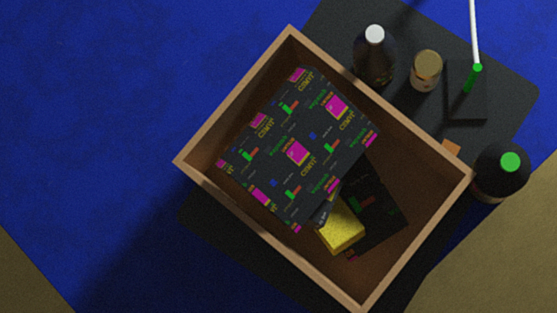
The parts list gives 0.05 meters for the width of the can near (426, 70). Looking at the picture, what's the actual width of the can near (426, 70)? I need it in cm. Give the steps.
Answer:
True size = 5.0 cm, as given
No estimate is needed, so the answer is 5.0 cm.
